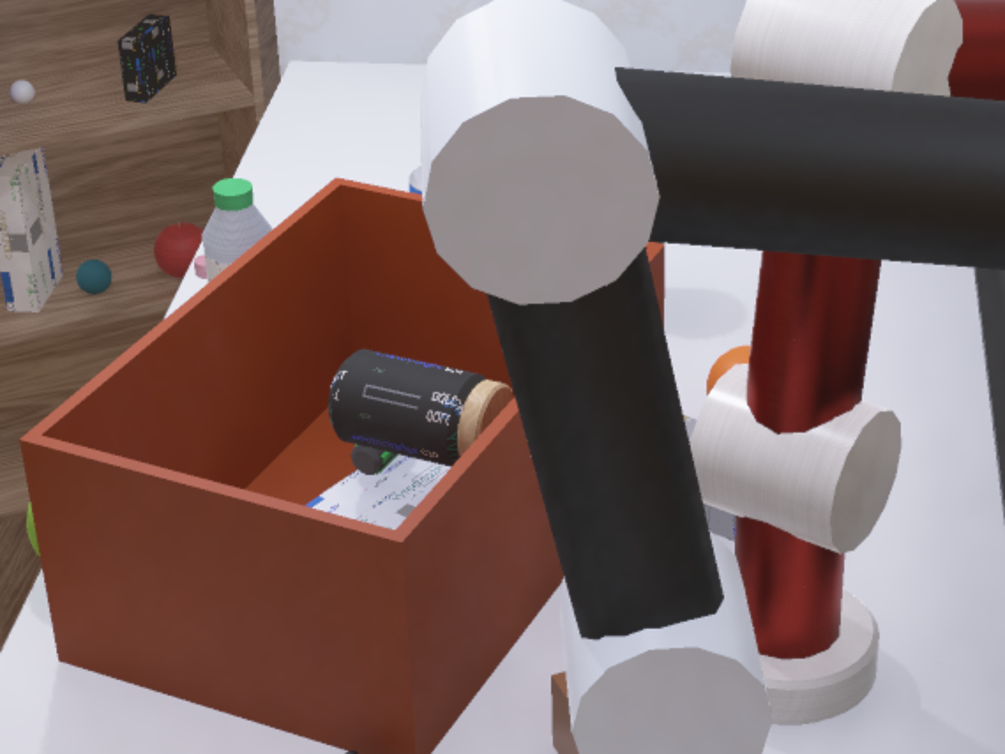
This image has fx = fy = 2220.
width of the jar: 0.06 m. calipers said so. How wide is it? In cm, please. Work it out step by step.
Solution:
True size = 6.0 cm (given)
No estimate is needed, so the answer is 6.0 cm.
